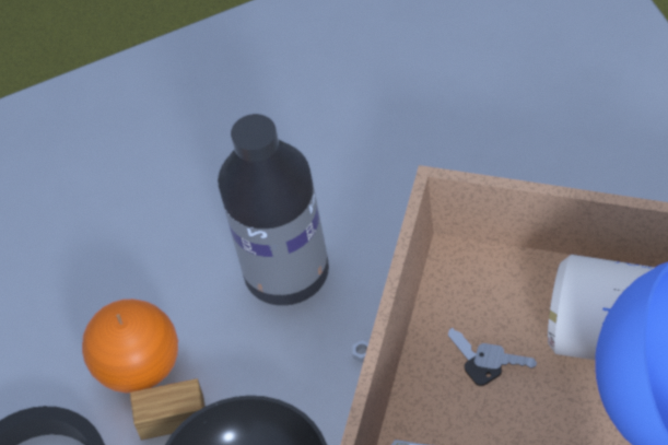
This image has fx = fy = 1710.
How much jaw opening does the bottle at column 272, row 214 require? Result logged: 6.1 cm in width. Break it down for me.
True span ≈ 6.1 cm (from the question)
There's nothing to calculate: the width is 6.1 cm.
